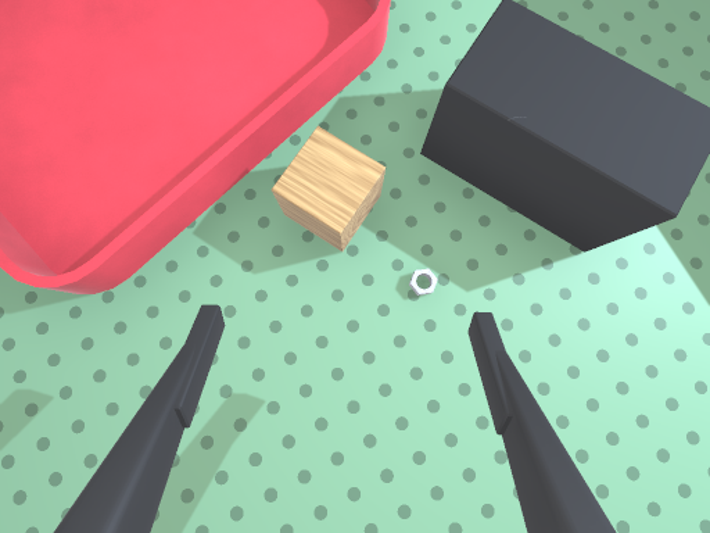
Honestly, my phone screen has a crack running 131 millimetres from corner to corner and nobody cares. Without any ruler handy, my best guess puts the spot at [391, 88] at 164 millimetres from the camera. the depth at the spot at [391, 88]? 240 millimetres
